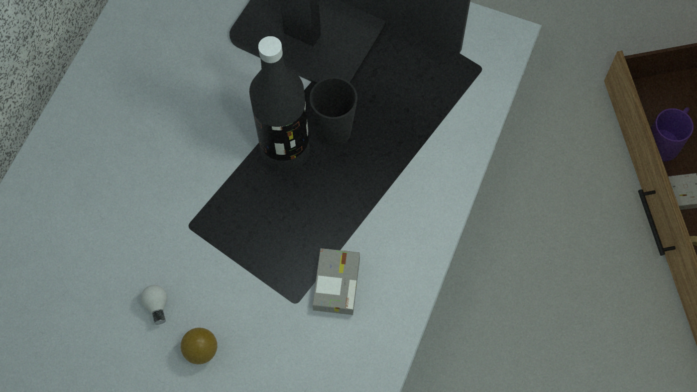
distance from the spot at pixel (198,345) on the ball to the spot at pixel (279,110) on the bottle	0.34 m
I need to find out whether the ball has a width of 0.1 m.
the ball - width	0.05 m
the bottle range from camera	1.38 m
